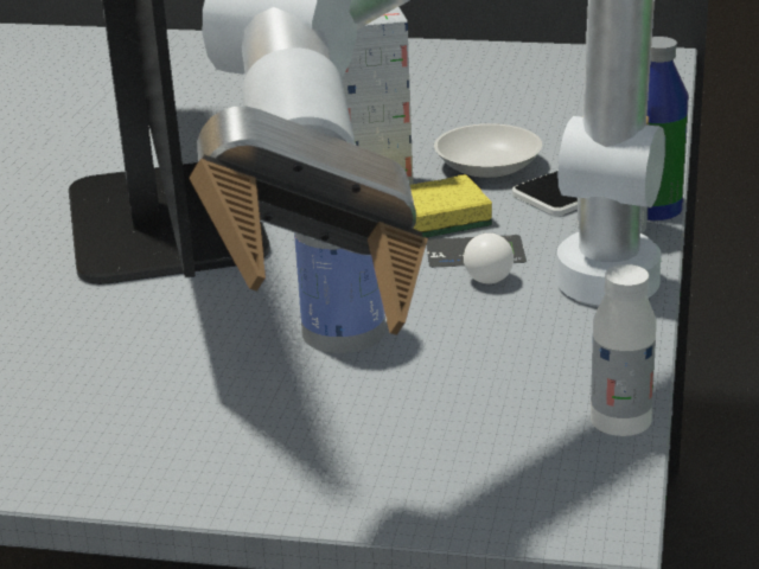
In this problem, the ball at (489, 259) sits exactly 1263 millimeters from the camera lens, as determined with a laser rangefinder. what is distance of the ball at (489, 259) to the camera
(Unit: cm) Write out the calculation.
Distance from the camera: about 126.3 cm (your figure)
So the depth is 126.3 cm.
